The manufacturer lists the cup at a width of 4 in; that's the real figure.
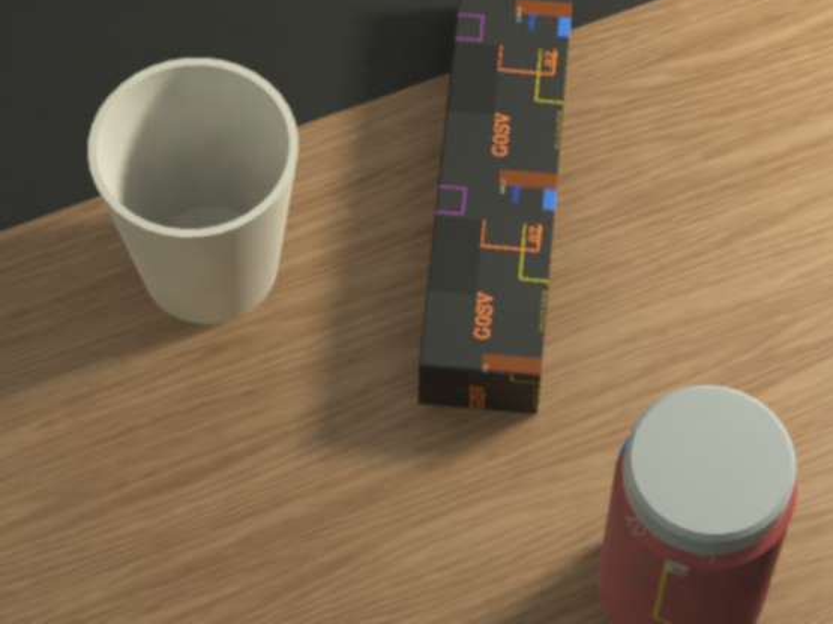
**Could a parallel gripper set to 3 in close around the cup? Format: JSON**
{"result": false}

